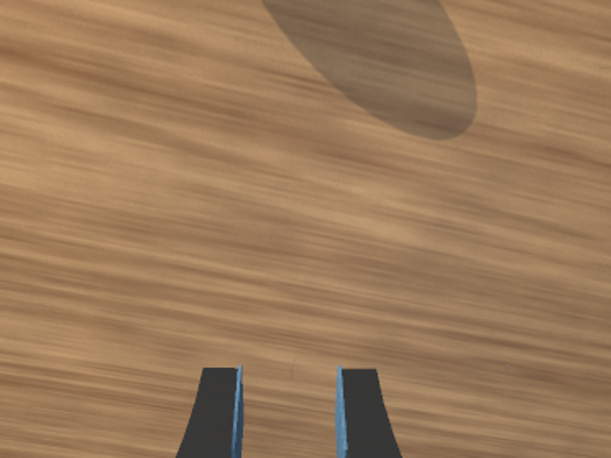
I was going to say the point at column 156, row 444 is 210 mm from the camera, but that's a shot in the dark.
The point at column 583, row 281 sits 312 mm from the camera.
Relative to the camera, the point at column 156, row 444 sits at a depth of 373 mm.
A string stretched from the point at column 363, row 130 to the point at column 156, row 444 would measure 205 mm.
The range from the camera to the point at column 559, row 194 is 285 mm.
